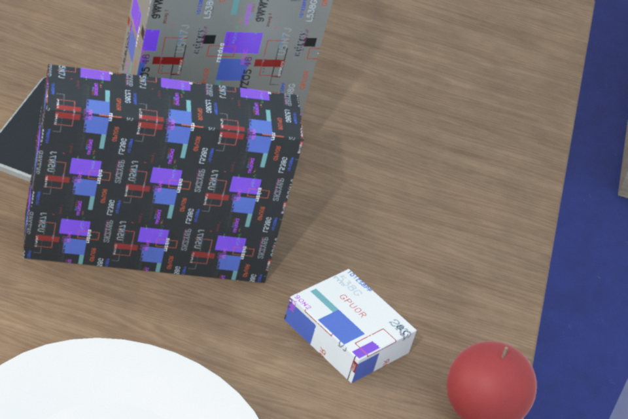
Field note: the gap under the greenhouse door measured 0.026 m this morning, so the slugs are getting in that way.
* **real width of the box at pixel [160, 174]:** 0.21 m
